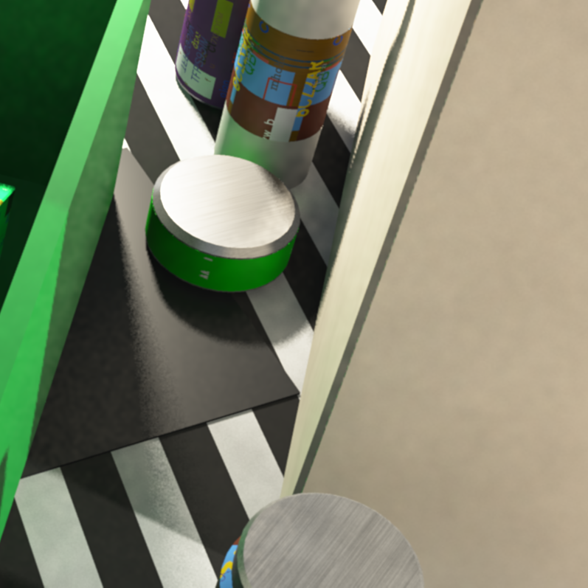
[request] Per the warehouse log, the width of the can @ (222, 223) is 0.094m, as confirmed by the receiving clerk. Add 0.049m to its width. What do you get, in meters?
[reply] 0.143m
